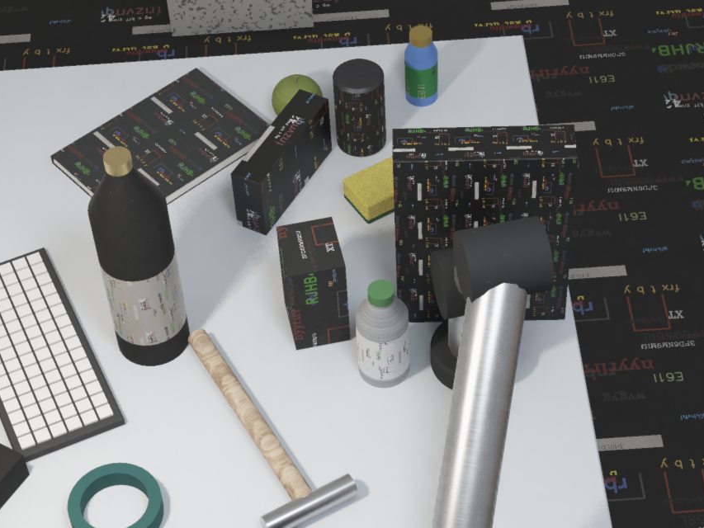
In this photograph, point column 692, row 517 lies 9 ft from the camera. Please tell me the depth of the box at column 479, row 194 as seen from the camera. 6.3 ft
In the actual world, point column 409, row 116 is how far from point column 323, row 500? 2.1 ft
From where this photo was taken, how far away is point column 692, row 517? 9 ft
